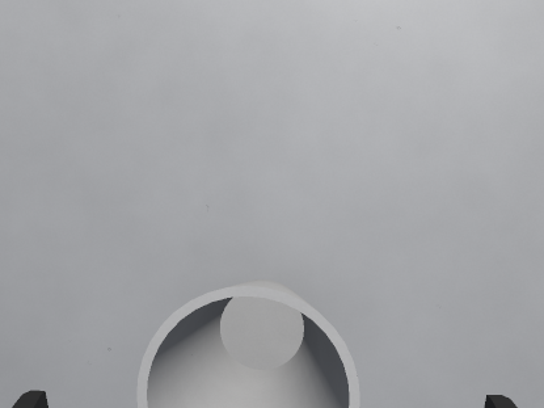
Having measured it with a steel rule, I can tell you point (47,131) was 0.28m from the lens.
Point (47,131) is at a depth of 0.28m.
